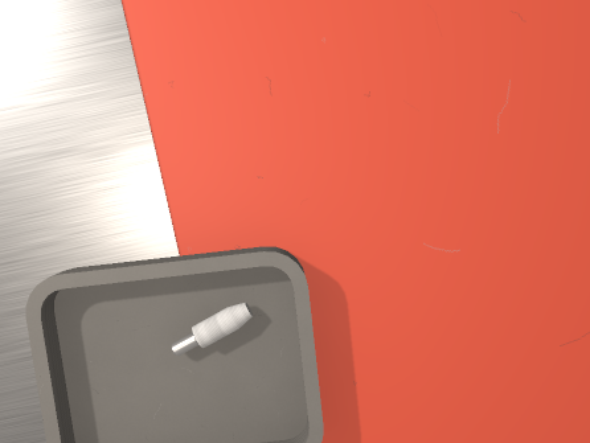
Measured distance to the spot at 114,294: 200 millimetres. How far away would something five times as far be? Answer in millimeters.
1000 millimetres
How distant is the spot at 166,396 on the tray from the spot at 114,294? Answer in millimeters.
Approx. 46 millimetres
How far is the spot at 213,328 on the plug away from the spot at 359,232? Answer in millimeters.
Approx. 68 millimetres
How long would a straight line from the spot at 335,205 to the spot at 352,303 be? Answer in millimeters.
Approx. 40 millimetres
